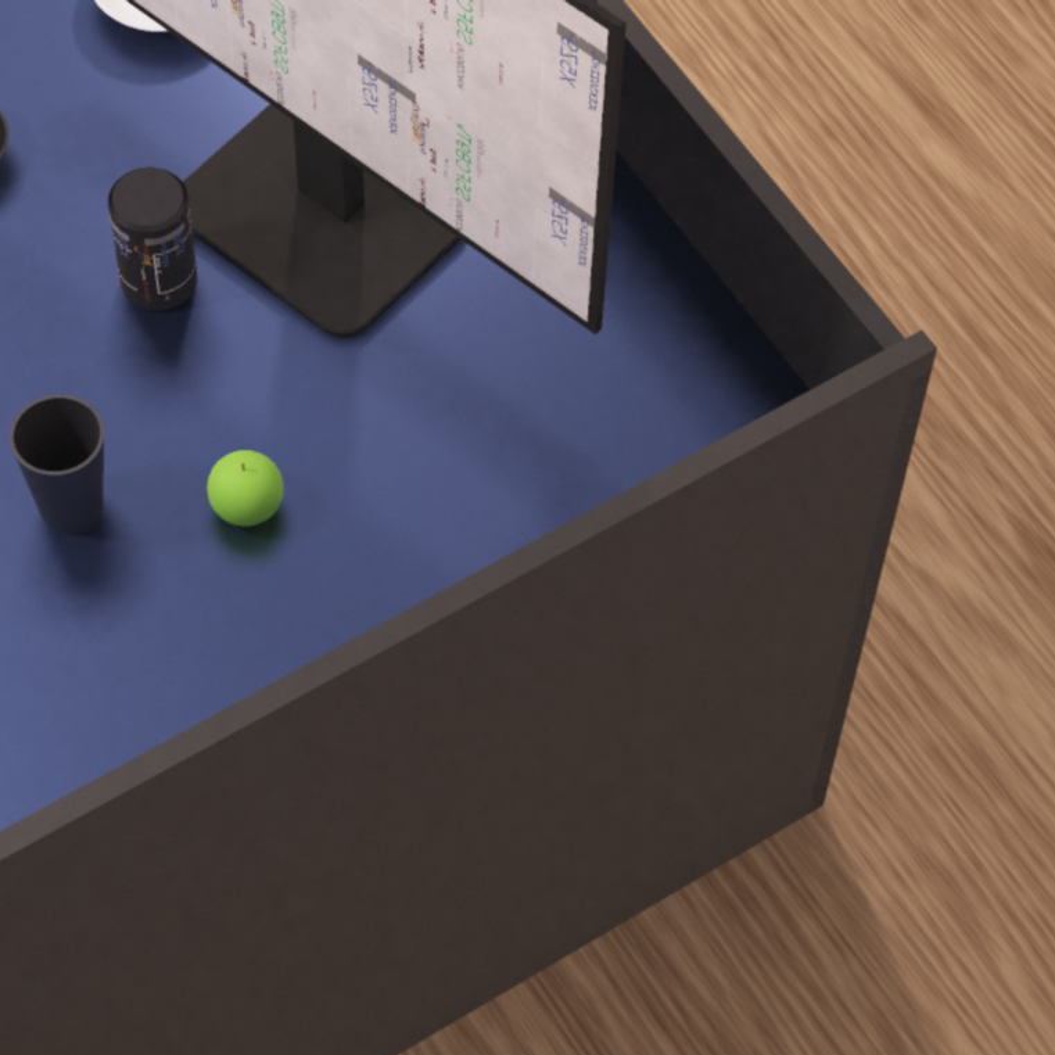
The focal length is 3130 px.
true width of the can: 0.2 ft
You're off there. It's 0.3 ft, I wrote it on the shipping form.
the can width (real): 0.3 ft
